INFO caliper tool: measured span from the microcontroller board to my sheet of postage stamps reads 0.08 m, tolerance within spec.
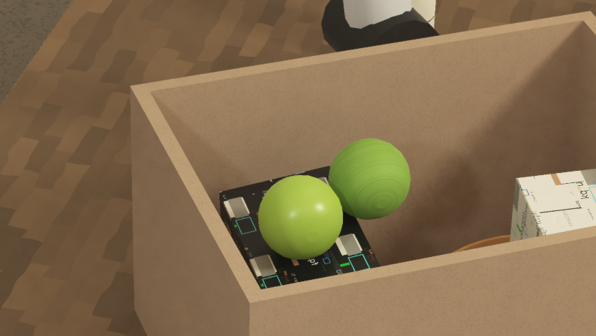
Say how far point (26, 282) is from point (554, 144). about 0.47 m
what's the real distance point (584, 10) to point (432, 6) about 0.22 m
